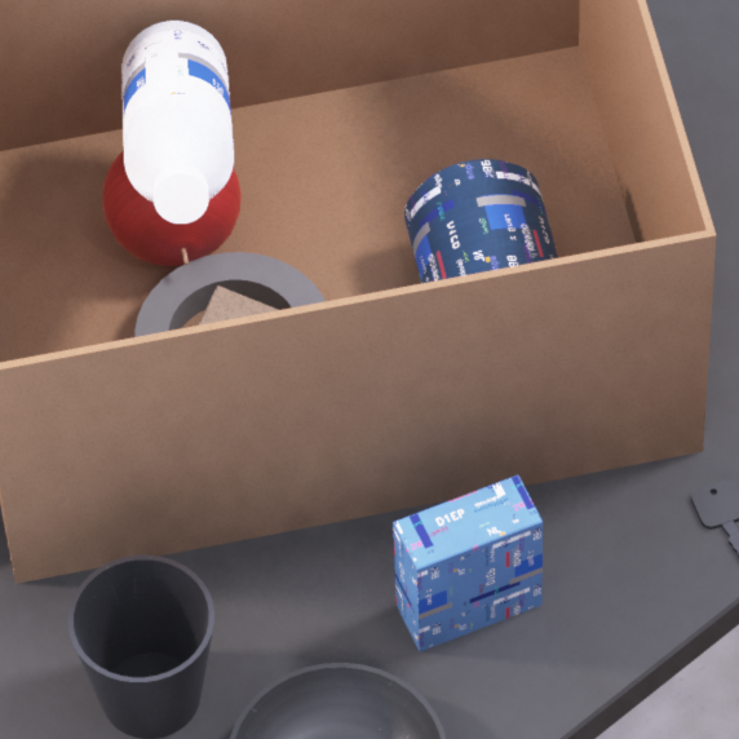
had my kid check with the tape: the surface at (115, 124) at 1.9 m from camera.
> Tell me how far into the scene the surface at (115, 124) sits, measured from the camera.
Depth: 1.9 m.
